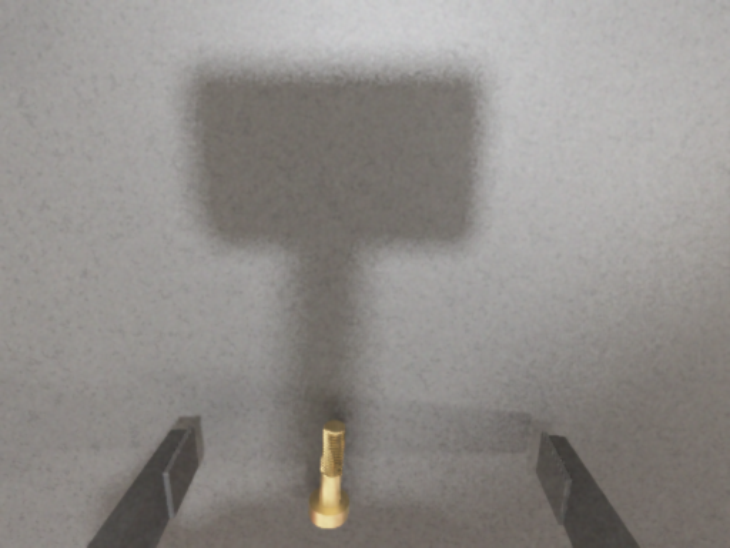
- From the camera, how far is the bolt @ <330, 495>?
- About 116 mm.
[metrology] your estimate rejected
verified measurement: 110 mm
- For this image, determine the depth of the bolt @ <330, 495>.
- You said it's 110 mm.
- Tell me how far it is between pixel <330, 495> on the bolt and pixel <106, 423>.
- It comes to 52 mm.
